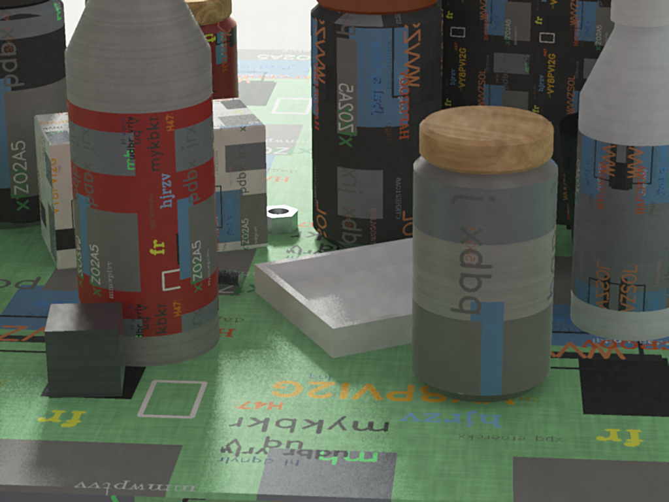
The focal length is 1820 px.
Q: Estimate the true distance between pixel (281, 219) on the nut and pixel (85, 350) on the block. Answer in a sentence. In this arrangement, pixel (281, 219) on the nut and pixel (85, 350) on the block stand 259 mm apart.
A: No need to estimate: it's 259 mm.
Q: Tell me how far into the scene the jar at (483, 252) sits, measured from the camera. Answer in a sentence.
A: It's 873 mm away.
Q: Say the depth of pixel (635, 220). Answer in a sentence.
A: The depth is 956 mm.
